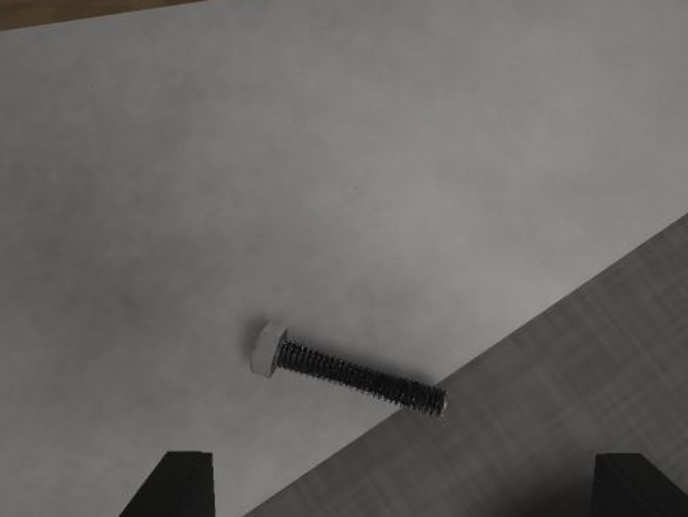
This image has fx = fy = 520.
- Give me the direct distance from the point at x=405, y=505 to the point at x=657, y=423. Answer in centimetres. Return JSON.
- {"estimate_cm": 10.6}
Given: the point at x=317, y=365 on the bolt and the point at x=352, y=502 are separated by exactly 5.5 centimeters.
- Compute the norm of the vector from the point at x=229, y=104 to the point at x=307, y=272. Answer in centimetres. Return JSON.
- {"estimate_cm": 8.9}
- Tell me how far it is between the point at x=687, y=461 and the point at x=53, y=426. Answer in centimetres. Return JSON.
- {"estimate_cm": 25.1}
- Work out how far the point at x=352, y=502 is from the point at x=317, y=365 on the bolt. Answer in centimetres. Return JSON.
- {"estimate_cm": 5.5}
